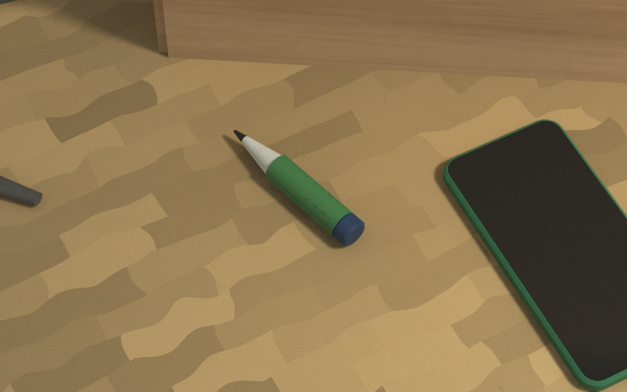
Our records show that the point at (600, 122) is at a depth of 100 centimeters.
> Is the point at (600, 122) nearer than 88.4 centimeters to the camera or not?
no
